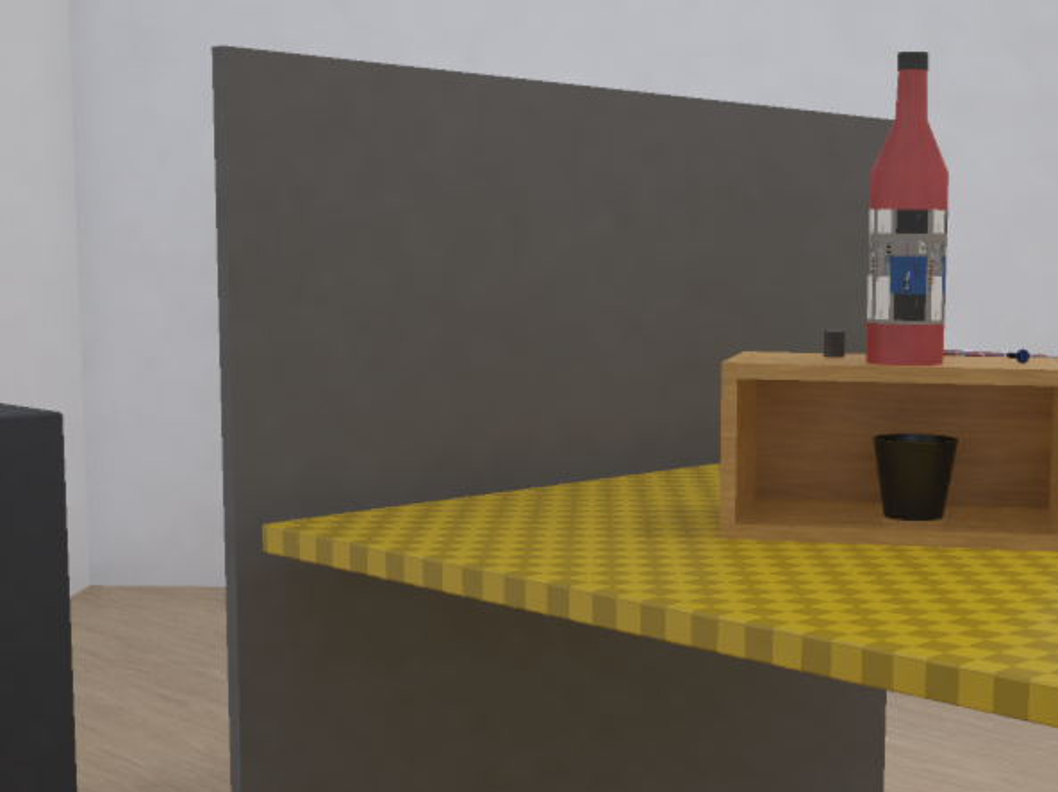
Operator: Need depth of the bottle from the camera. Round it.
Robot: It's about 1.6 m away.
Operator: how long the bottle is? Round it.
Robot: I'd put the bottle at 0.3 m.
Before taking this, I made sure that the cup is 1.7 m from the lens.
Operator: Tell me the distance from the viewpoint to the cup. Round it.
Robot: It's 1.7 m.
